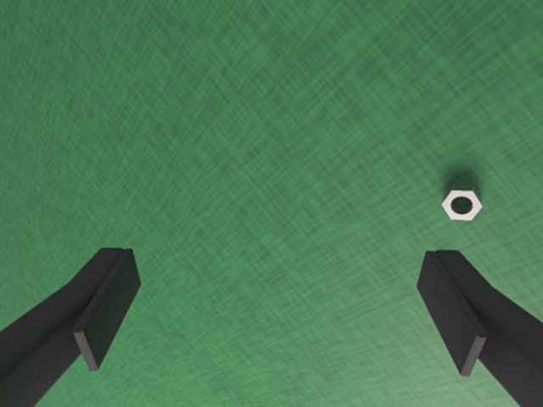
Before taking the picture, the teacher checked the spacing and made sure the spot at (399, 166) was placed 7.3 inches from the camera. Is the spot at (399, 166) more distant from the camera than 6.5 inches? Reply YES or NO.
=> YES
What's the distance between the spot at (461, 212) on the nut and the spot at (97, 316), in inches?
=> 6.6 inches
